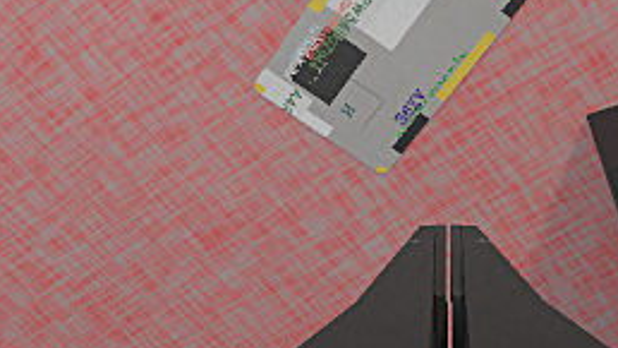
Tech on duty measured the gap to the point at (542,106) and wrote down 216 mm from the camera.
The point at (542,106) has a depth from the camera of 216 mm.
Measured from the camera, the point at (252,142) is 246 mm away.
